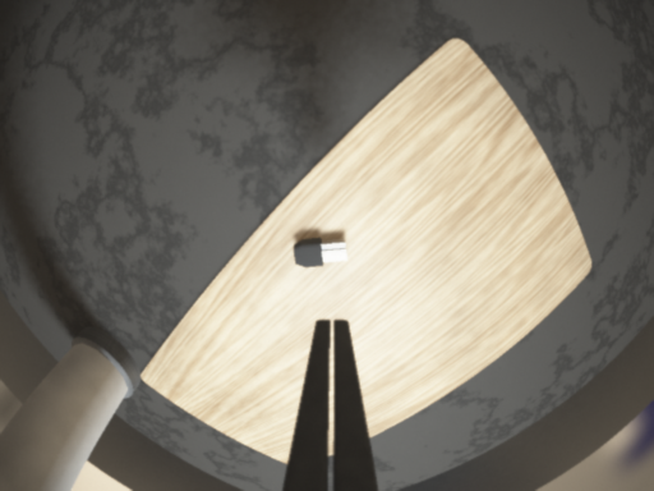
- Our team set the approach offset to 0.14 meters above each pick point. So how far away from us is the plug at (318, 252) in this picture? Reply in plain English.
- It's 0.17 meters away.
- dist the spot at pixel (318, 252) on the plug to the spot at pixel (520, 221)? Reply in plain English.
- Looks like 0.15 meters.
